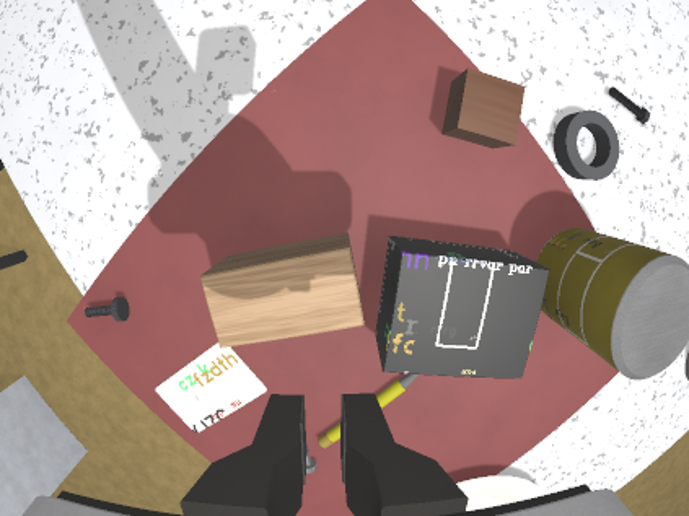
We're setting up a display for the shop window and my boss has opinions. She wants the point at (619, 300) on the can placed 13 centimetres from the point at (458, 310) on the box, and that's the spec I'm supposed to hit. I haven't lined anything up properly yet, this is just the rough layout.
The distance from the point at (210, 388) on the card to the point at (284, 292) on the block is 13.7 centimetres.
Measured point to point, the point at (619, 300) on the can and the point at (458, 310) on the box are 9.2 centimetres apart.
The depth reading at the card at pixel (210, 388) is 29 centimetres.
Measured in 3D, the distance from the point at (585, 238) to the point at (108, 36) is 38 centimetres.
